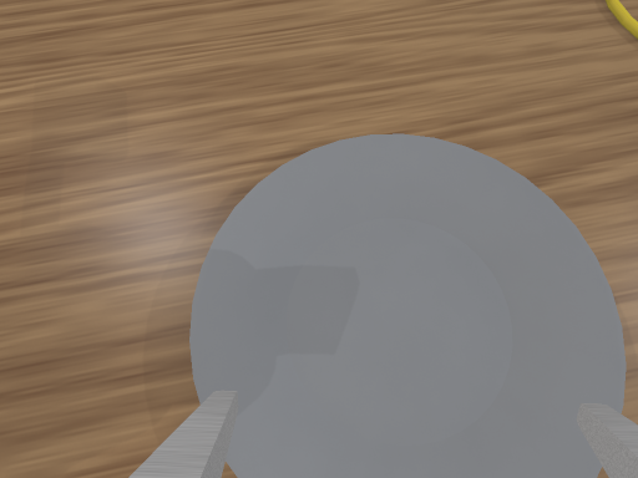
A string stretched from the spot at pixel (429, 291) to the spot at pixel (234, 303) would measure 9.6 cm.
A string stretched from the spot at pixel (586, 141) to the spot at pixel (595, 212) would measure 4.6 cm.
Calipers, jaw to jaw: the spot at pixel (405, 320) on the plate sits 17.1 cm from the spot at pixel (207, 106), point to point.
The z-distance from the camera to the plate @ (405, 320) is 21 cm.
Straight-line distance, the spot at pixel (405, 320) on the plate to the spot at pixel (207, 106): 17.1 cm.
